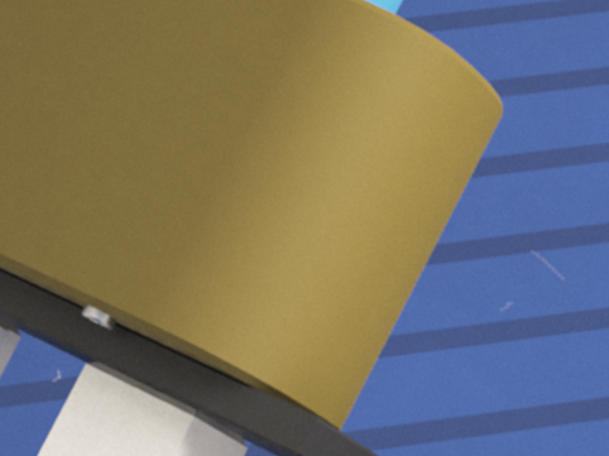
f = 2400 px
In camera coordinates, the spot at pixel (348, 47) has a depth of 0.326 m.
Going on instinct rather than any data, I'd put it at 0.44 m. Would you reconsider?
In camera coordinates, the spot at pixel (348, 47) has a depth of 0.326 m.
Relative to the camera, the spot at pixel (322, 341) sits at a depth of 0.327 m.
